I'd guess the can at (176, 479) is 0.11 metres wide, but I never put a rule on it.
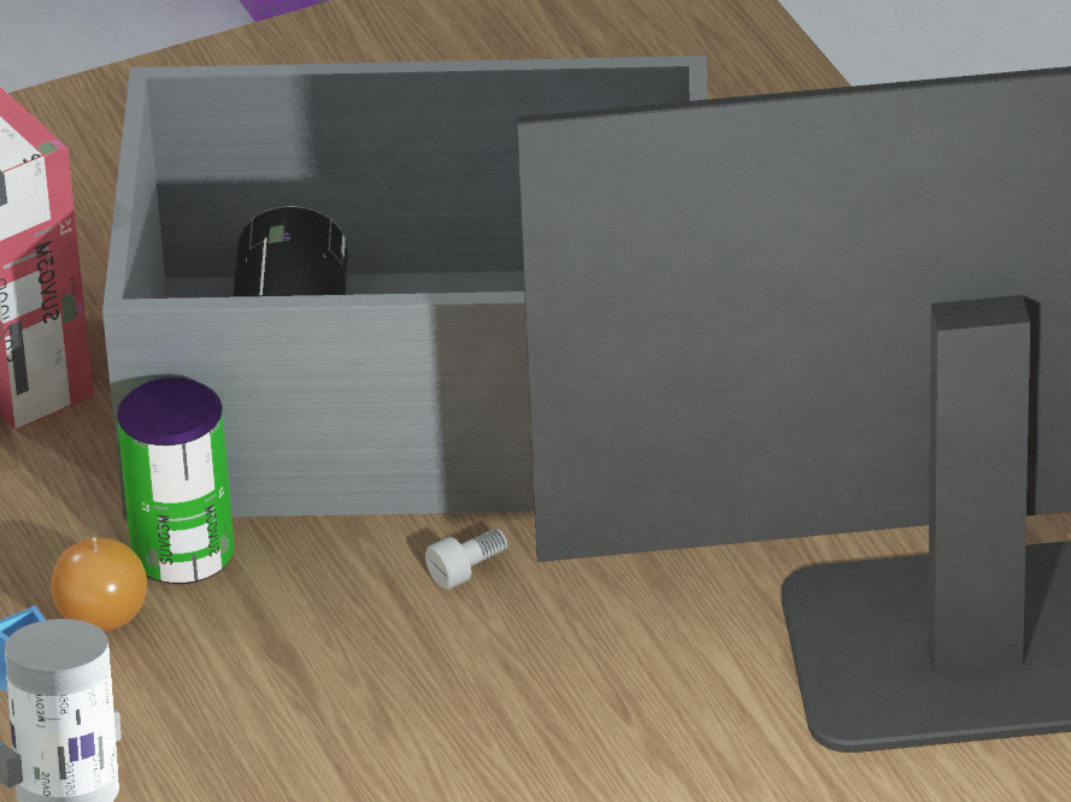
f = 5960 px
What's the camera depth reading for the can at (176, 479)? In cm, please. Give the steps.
Physical size ≈ 6.5 cm
Edge pixels: (124, 485), (227, 476)
Size in the image = √((227 - 124)² + (485 - 476)²) = 103 px
Depth = focal length × physical size / size in the image = 5960 × 6.5 / 103 = 376.1 cm
